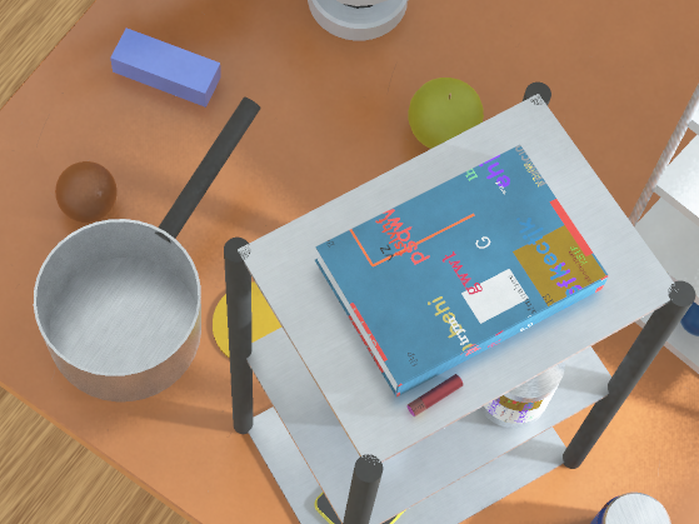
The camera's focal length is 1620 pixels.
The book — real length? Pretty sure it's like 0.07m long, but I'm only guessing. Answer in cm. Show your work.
Depth ≈ 121.0 cm
Endpoints: (353, 323), (565, 212)
Span in the image = √((565 − 353)² + (323 − 212)²) = 239 px
True span = depth × span in the image ÷ focal length = 121.0 × 239 ÷ 1620 = 17.9 cm
